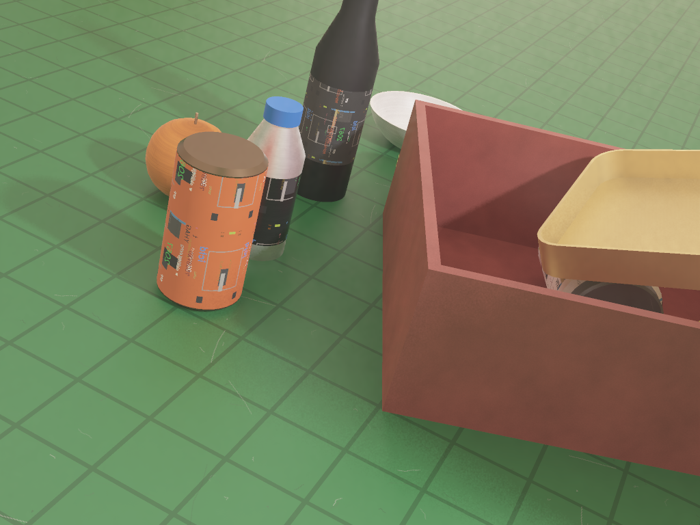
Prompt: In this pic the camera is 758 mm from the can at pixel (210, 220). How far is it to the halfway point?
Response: 379 mm

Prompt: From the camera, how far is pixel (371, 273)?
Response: 928 mm

